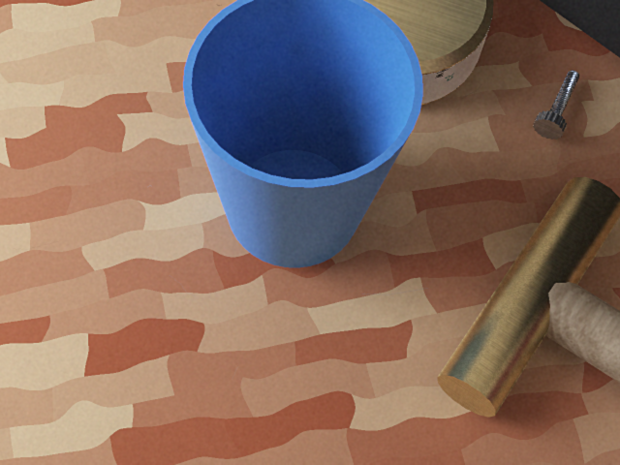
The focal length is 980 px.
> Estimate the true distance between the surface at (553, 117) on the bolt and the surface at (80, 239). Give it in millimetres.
221
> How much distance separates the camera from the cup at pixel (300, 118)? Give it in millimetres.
431
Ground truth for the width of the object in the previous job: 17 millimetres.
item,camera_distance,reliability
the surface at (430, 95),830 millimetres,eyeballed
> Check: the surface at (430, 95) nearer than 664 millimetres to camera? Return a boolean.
true
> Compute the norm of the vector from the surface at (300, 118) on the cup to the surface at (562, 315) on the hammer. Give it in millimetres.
138
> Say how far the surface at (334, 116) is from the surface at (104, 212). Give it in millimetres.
111
